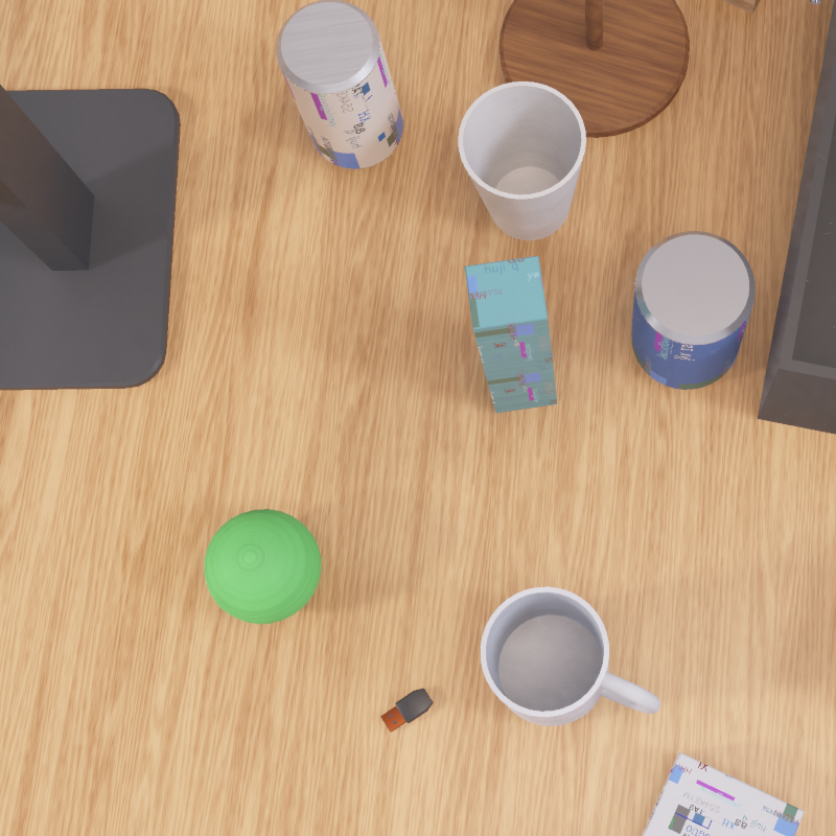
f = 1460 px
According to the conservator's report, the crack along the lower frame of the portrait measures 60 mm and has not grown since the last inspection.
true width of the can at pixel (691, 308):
70 mm
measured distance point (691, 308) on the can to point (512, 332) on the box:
124 mm
